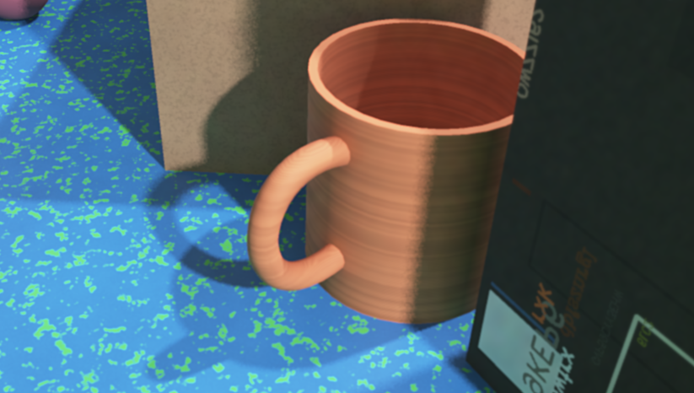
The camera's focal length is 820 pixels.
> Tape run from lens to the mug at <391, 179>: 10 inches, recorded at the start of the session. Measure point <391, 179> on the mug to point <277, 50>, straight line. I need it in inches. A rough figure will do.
4
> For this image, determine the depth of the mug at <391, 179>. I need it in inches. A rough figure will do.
10
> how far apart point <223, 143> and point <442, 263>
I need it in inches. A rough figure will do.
5
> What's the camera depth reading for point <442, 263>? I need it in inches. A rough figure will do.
11
